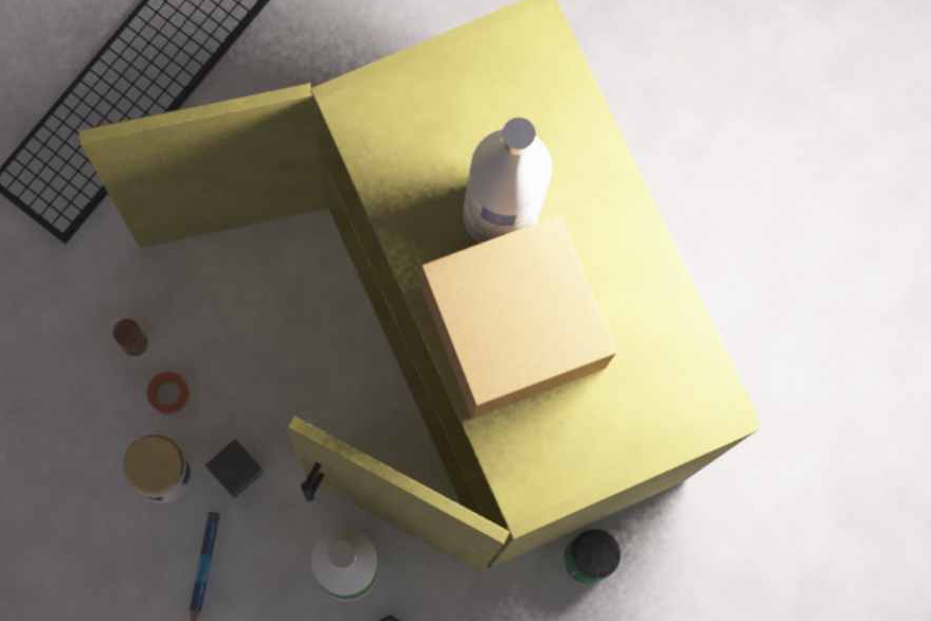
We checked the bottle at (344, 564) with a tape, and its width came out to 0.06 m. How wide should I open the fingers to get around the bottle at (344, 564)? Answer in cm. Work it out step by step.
Physical size = 6.0 cm (given)
No estimate is needed, so the answer is 6.0 cm.
